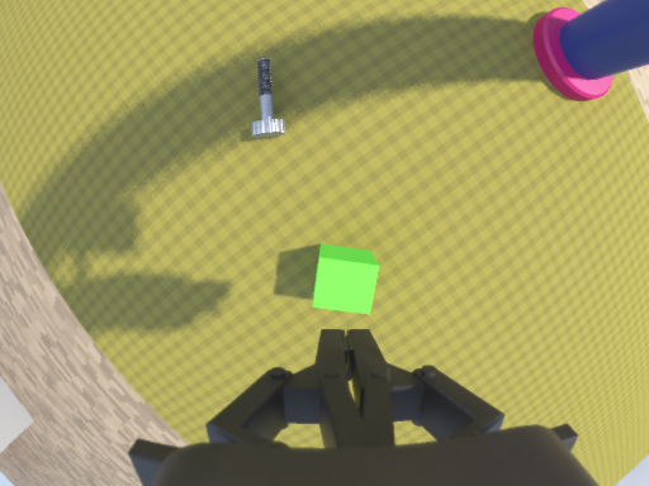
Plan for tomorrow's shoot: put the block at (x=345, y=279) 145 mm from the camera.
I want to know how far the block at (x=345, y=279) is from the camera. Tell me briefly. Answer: Approximately 205 mm.
